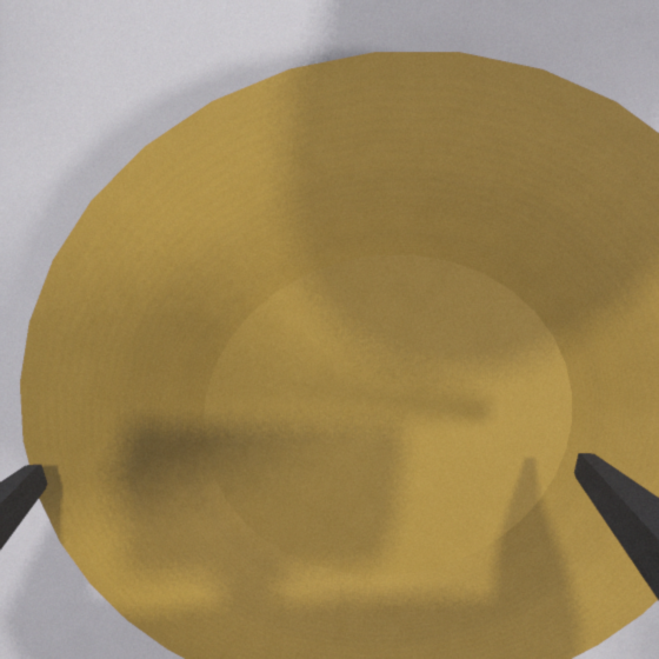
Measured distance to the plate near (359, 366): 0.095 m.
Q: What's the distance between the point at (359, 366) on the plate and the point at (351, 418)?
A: 0.012 m
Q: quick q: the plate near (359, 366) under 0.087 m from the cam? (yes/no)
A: No
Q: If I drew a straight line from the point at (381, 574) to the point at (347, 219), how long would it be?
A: 0.087 m
